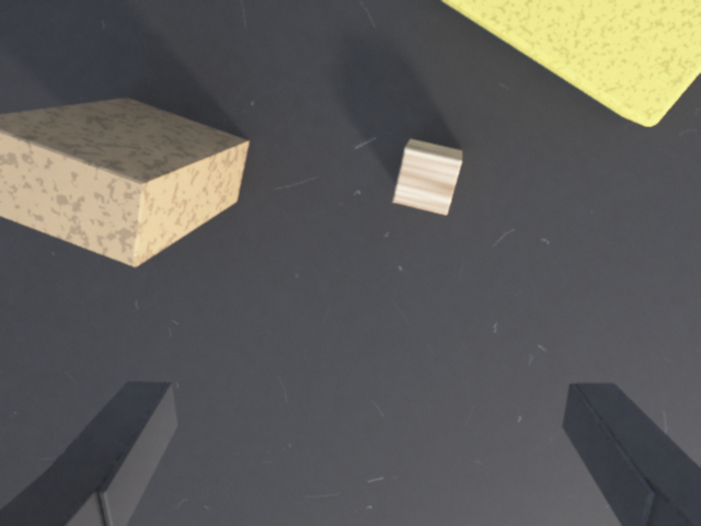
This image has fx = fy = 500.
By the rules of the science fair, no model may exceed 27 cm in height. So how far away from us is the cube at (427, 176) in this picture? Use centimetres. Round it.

22

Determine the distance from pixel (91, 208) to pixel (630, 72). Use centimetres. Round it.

20

